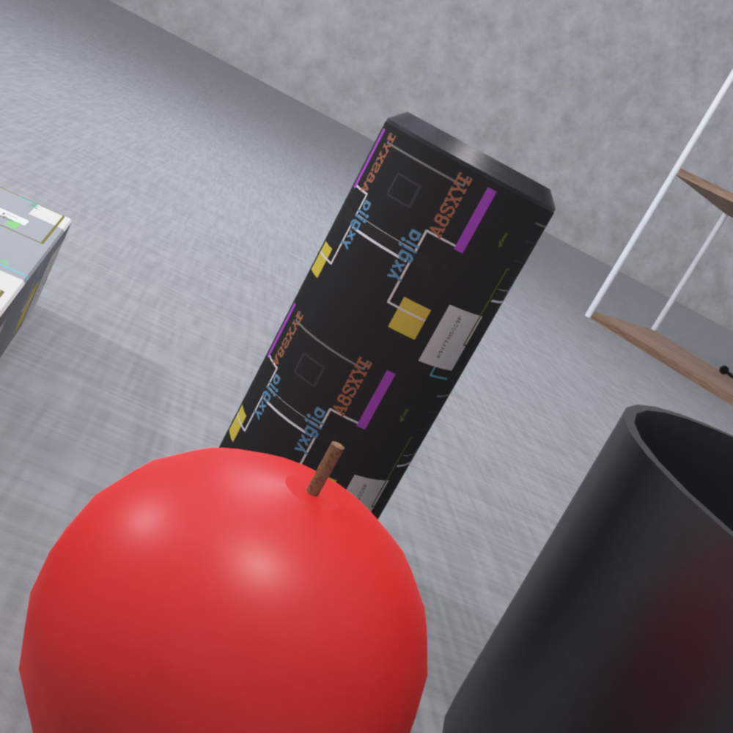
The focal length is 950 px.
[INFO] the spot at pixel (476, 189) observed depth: 23.9 centimetres
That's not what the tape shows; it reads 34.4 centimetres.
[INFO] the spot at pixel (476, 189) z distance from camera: 34.4 centimetres
